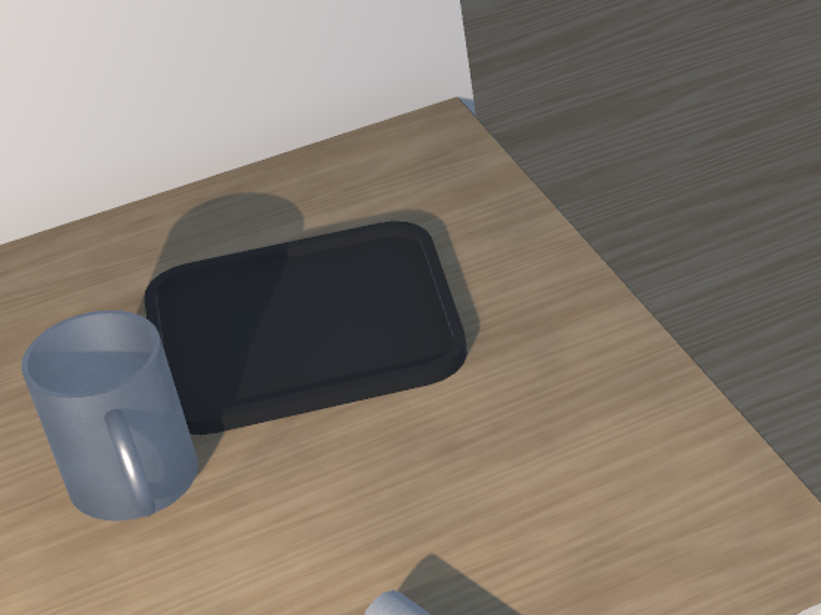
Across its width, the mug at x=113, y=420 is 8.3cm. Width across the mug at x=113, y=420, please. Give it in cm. 8.3
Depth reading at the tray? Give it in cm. 130.1
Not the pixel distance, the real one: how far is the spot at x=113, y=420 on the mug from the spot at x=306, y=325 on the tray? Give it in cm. 22.9
